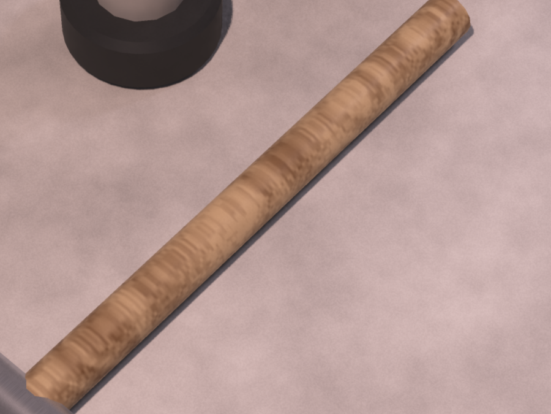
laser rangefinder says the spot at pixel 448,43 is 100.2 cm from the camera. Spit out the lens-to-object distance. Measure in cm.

100.2 cm

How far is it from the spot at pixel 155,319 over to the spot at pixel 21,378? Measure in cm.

7 cm

